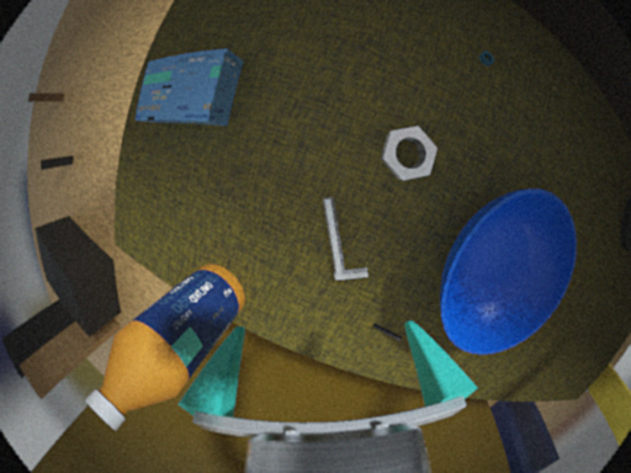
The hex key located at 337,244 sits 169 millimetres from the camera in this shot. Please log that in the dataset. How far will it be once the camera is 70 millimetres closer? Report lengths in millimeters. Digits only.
99

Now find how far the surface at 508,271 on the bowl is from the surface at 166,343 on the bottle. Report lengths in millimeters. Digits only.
270

